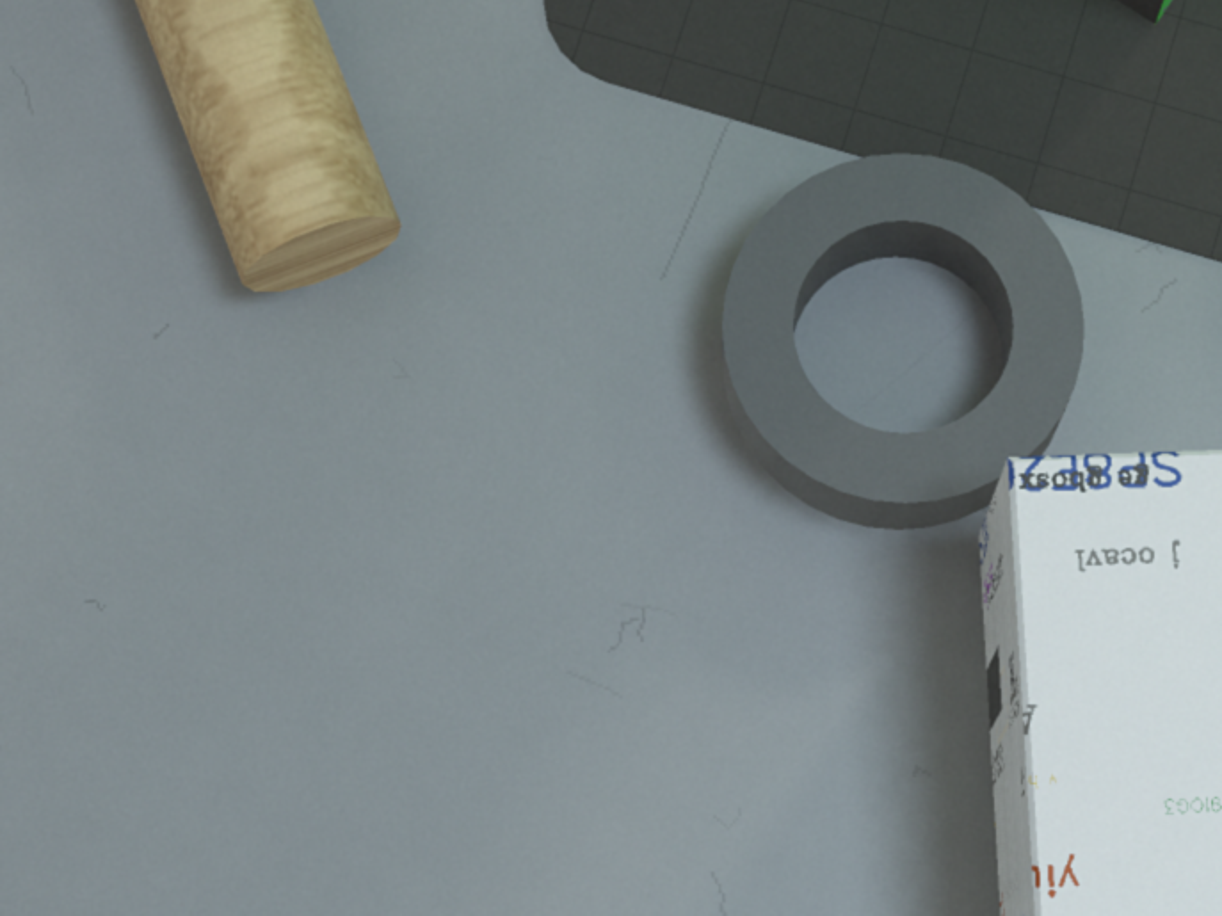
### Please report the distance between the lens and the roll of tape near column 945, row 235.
around 48.3 centimetres

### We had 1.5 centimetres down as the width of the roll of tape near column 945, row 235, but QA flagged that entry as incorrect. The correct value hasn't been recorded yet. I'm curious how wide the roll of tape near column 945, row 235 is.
around 5.2 centimetres

